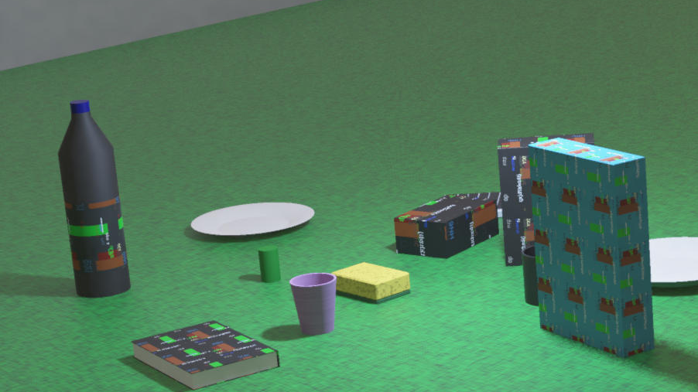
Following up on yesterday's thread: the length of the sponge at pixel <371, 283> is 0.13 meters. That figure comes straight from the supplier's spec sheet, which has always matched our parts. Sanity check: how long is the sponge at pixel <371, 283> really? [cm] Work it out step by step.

True size = 13.0 cm (given)
So the length is 13.0 cm.
